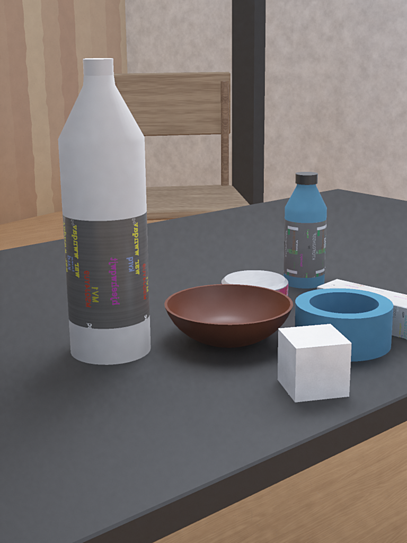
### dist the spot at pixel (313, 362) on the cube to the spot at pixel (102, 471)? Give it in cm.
22.6 cm.

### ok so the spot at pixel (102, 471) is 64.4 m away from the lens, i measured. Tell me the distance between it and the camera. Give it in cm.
64.4 m can't be right. It looks like about 64.4 cm.

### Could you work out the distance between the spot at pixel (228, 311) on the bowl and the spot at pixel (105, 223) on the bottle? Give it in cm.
22.8 cm.

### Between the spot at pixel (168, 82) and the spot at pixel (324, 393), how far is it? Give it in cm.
213.4 cm.

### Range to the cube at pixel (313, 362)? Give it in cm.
75.4 cm.

